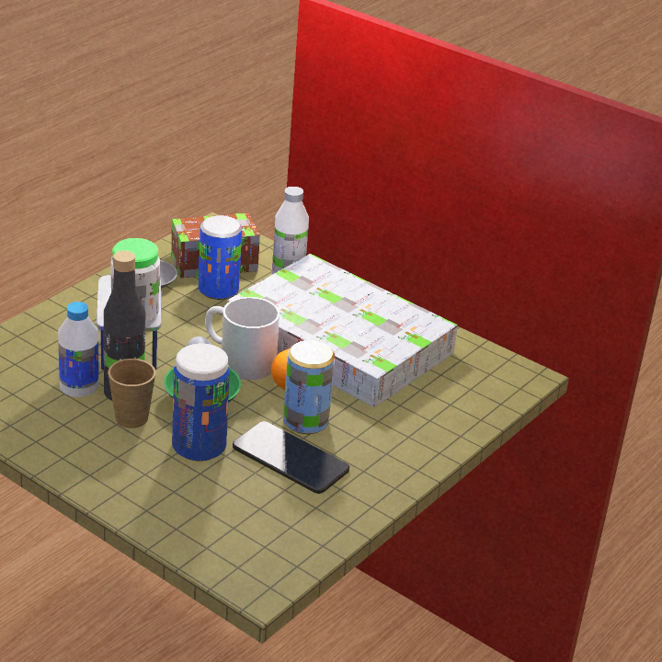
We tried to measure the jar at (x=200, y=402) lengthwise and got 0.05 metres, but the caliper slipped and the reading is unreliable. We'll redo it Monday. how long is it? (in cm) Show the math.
Depth ≈ 207.4 cm
Opposite edges: (199, 460), (202, 344)
Size in pixels = √((202 - 199)² + (460 - 344)²) = 116 px
Focal length ≈ 1520 px
Physical size = depth × size in pixels / focal length = 207.4 × 116 / 1520 = 15.8 cm
